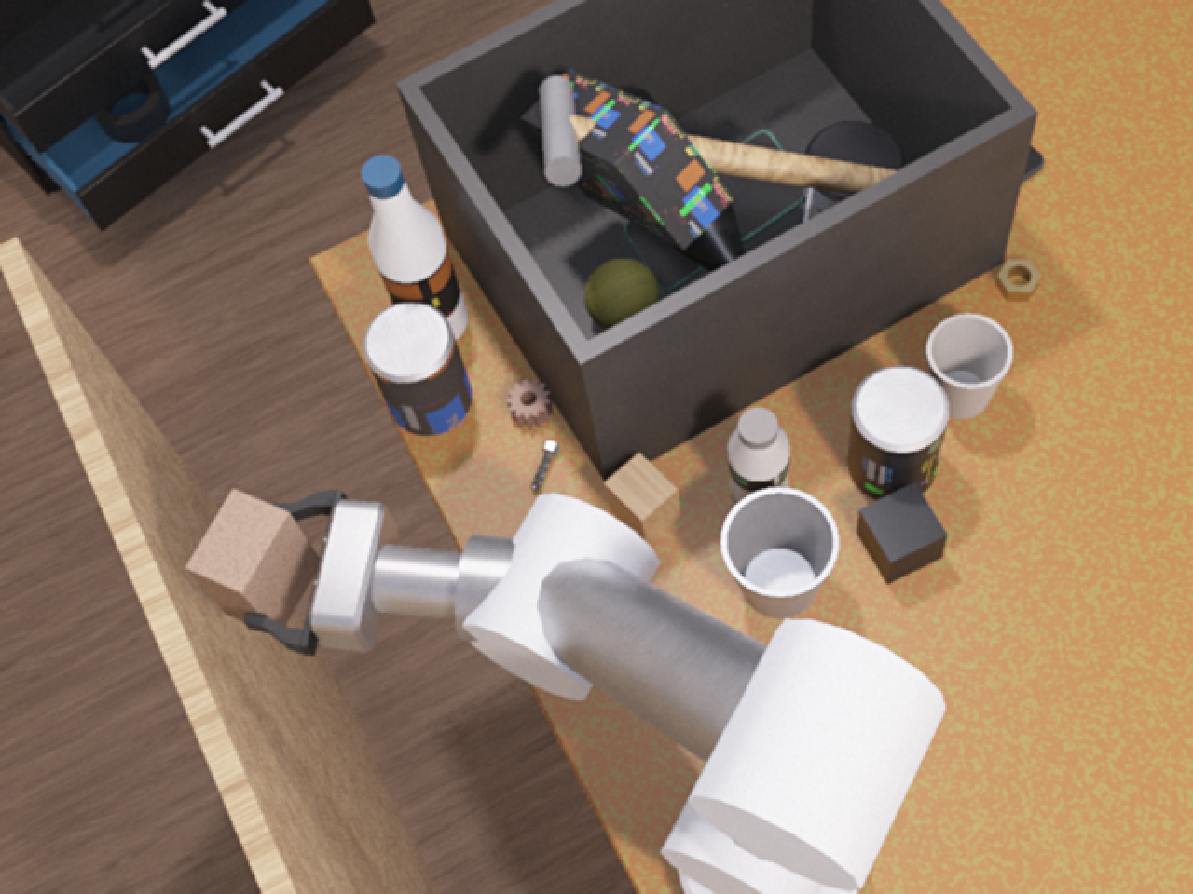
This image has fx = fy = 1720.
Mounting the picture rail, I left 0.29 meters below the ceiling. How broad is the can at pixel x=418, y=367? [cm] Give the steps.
Depth: about 139.8 cm
Edges: (377, 384), (459, 354)
Size in pixels = sqrt((459 - 377)^2 + (384 - 354)^2) = 87 px
True size = depth * size in pixels / focal length = 139.8 * 87 / 1720 = 7.1 cm
